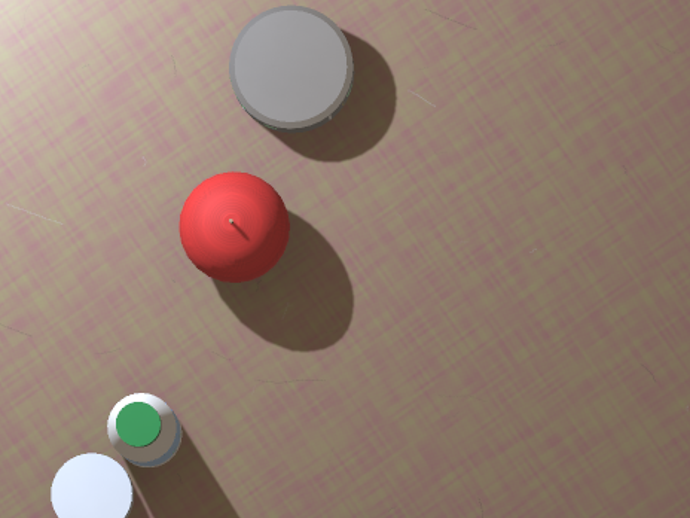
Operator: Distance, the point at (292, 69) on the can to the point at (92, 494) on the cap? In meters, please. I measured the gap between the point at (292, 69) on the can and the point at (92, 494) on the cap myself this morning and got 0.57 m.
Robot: 0.57 m.
